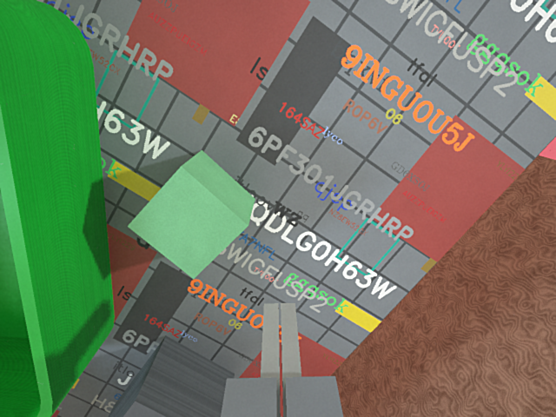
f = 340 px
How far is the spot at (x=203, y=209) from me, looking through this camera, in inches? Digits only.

7

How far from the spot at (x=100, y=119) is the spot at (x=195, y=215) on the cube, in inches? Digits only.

3

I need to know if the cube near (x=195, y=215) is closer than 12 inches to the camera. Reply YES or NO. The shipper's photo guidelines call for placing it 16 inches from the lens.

YES

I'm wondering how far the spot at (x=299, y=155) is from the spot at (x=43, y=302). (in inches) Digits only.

6

